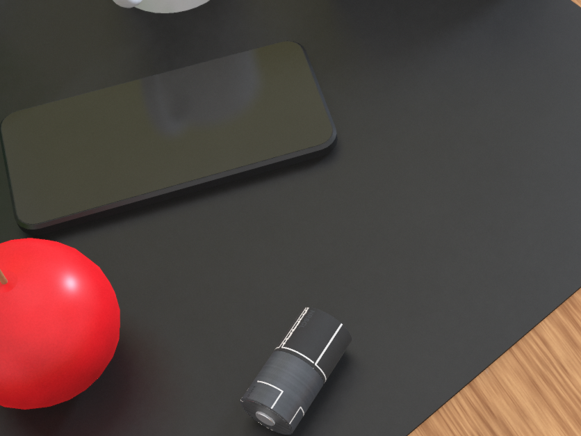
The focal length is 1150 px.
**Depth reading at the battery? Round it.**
0.48 meters.

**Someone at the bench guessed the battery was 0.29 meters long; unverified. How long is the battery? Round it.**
0.05 meters.

